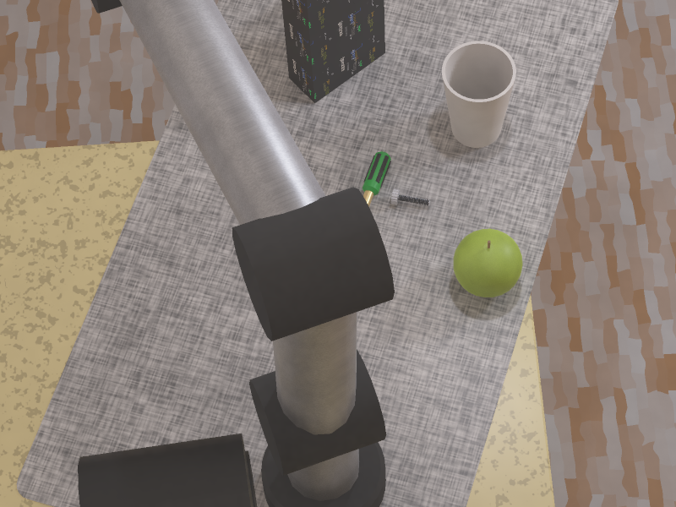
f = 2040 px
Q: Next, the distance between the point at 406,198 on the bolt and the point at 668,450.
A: Between the point at 406,198 on the bolt and the point at 668,450, the distance is 0.69 meters.
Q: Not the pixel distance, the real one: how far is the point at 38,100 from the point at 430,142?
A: The straight-line distance between the point at 38,100 and the point at 430,142 is 0.92 meters.
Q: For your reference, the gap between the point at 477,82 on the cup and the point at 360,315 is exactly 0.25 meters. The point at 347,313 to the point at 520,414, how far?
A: Measured point to point, the point at 347,313 and the point at 520,414 are 0.44 meters apart.
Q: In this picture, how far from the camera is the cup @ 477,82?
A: Measured from the camera, the cup @ 477,82 is 1.87 meters away.
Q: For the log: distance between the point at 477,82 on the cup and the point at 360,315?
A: Going straight from the point at 477,82 on the cup to the point at 360,315 covers 0.25 meters.
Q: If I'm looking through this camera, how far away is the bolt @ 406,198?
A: The distance between the lens and the bolt @ 406,198 is 1.85 meters.
